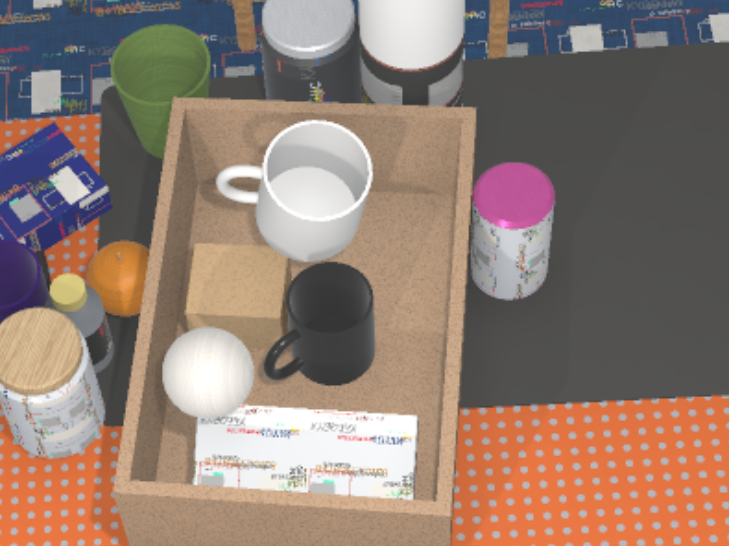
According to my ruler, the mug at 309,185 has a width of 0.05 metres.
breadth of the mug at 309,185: 0.05 metres
